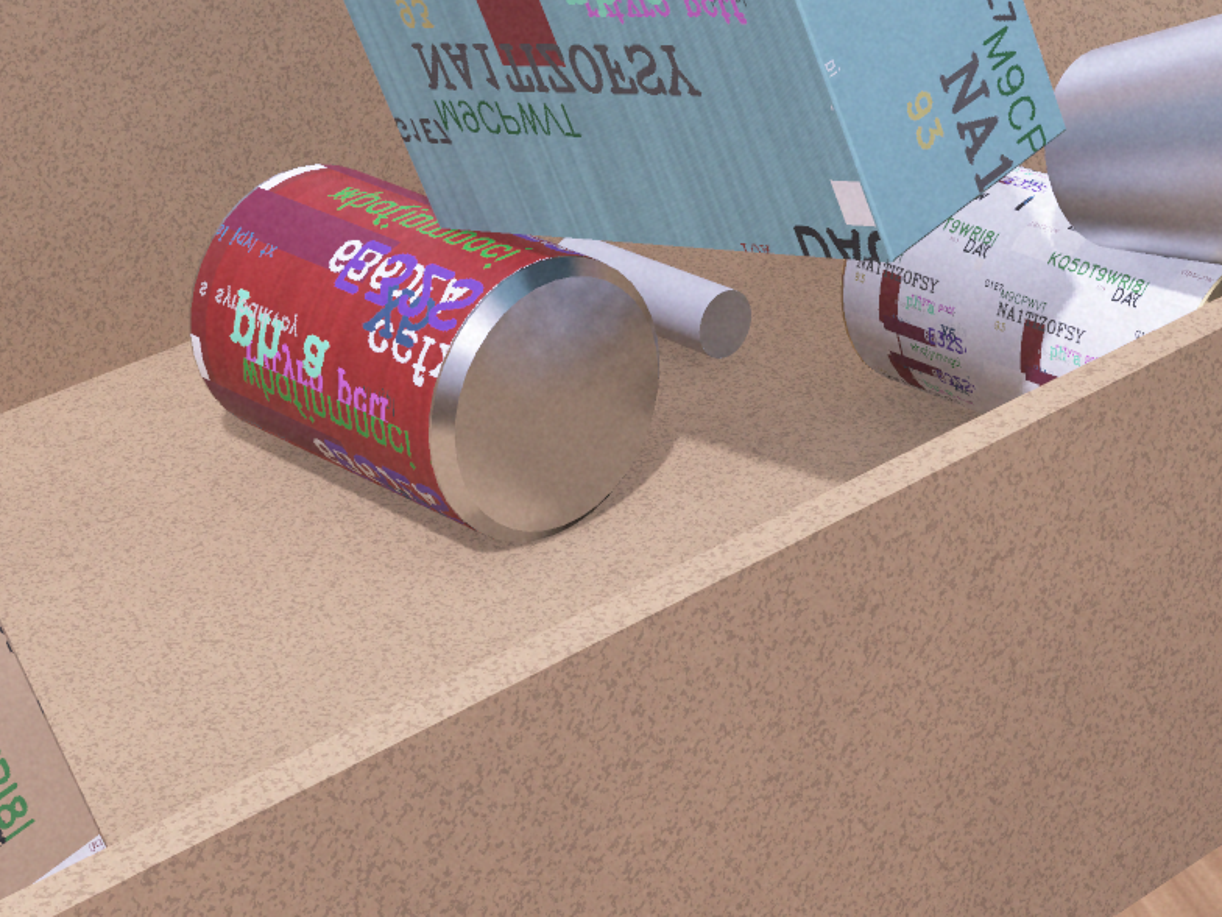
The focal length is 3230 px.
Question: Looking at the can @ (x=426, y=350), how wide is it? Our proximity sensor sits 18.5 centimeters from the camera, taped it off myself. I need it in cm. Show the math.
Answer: Depth ≈ 80.7 cm
Endpoints: (365, 478), (474, 231)
Size in the image = √((474 − 365)² + (478 − 231)²) = 270 px
Physical size = depth × size in the image / focal length = 80.7 × 270 / 3230 = 6.7 cm
